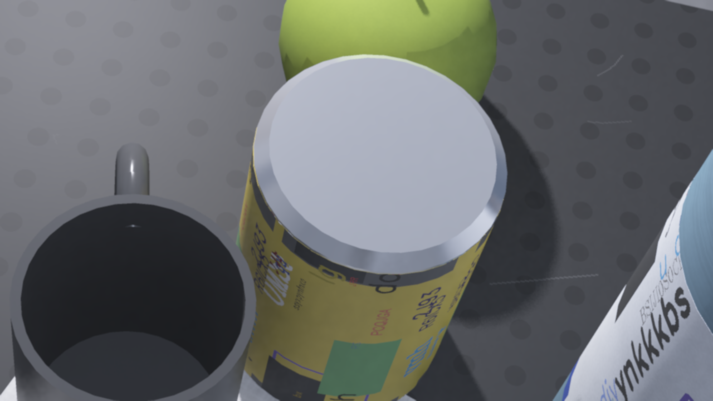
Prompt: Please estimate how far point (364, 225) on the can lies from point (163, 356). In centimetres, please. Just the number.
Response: 11.8

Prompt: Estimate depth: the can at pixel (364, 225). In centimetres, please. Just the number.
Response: 43.8

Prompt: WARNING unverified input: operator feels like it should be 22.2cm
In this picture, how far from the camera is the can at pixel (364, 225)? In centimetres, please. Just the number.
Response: 43.8

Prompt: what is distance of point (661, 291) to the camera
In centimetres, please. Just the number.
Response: 40.7

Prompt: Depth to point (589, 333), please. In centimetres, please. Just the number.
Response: 55.9

